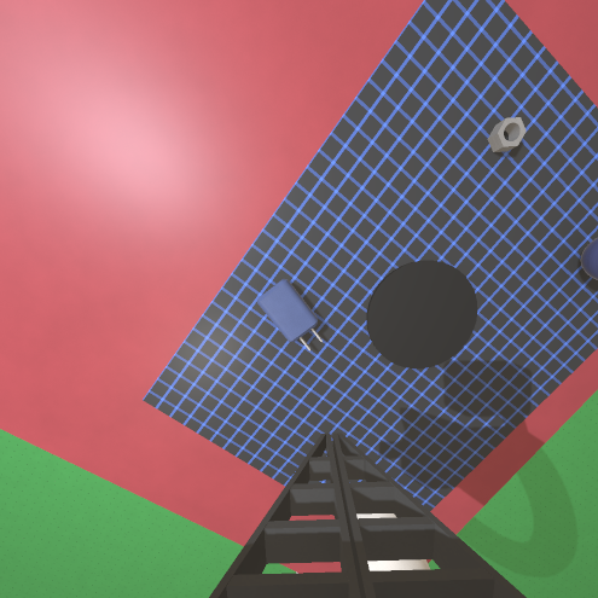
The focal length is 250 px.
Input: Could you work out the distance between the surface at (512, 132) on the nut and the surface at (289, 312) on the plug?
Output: roughly 0.224 m
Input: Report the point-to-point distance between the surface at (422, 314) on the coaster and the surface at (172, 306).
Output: I get 0.221 m.
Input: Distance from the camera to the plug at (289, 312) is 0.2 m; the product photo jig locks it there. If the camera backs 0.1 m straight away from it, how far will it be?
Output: That comes to 0.3 m.
